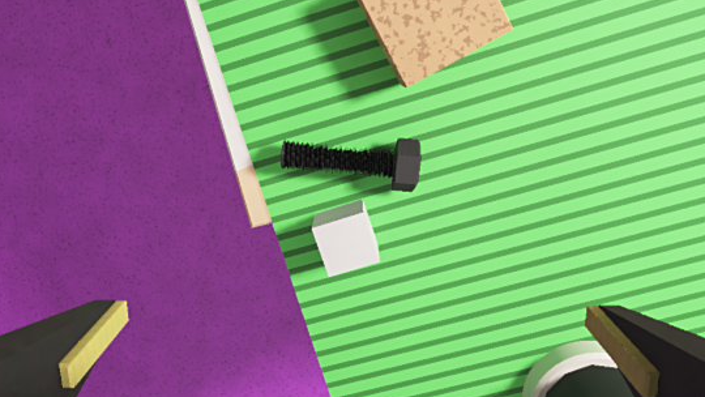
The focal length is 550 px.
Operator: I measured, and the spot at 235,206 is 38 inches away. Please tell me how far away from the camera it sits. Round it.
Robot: 38 inches
